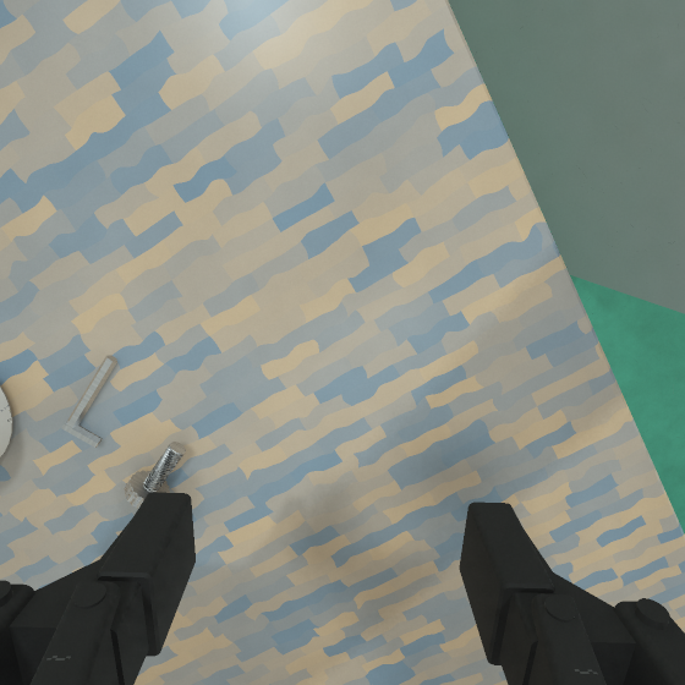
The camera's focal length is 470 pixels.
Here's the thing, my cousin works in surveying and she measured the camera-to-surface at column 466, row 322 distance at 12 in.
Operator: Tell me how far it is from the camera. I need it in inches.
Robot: 12 in, going by the figure you gave.
